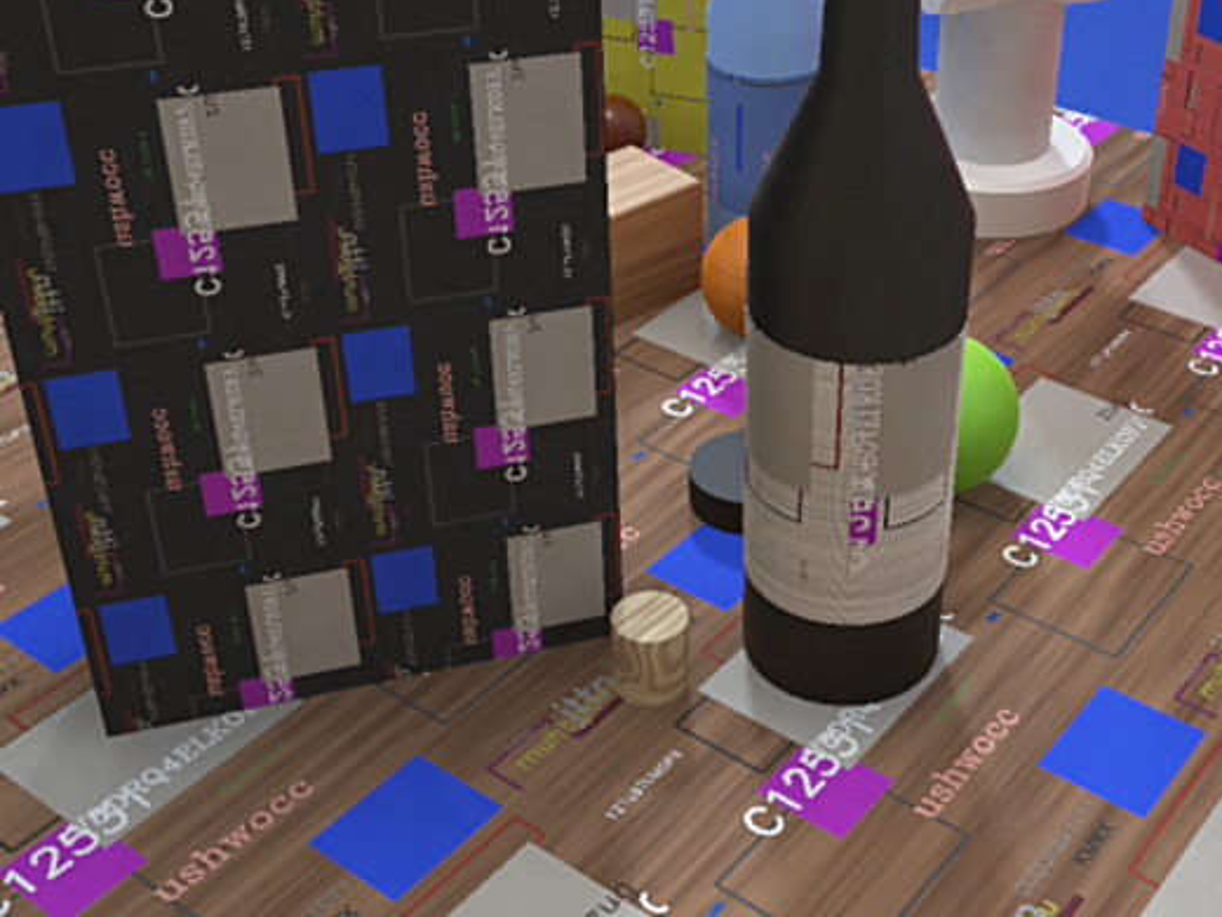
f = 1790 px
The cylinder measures 27 mm across.
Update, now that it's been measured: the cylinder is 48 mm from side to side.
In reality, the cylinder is 48 mm wide.
